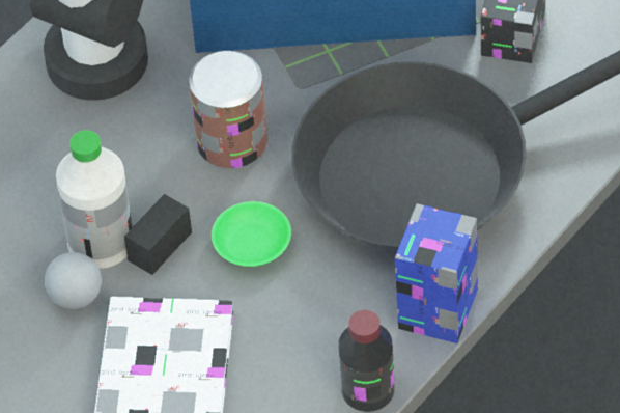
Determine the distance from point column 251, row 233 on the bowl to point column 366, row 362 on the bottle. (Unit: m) 0.26 m
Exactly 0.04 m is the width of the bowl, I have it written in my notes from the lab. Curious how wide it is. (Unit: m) 0.04 m
